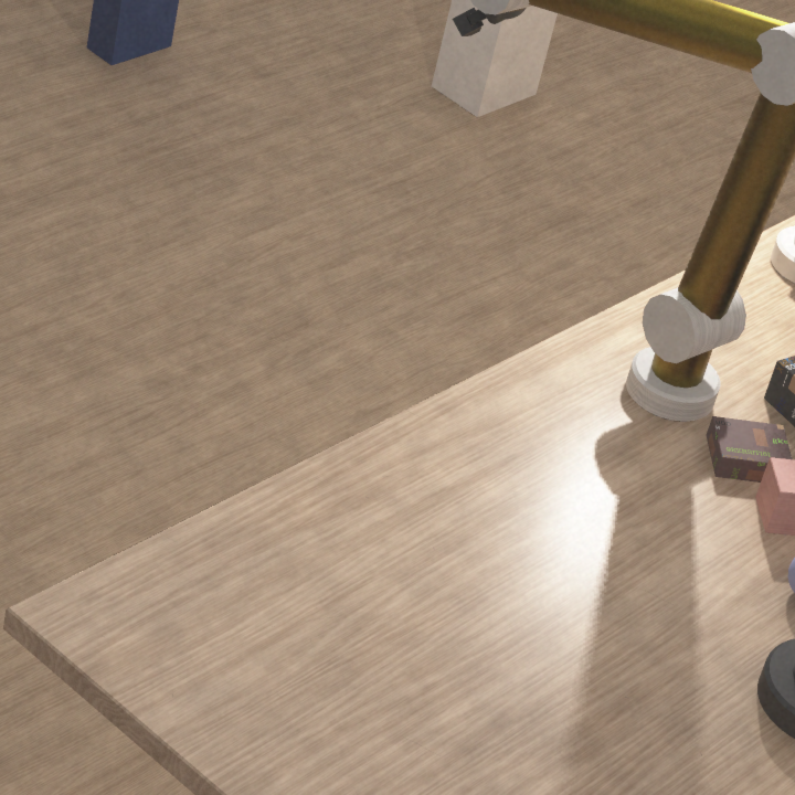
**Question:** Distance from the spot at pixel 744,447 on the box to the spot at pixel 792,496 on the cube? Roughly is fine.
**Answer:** I'd say 0.1 m.

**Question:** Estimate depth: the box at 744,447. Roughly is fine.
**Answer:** Estimated at 2.9 m.

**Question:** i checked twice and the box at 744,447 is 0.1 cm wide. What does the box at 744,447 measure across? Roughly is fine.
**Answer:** It looks closer to 0.1 m, so I'd double-check that 0.1 cm.

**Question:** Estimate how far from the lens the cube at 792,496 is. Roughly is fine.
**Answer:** I'd say 2.8 m.

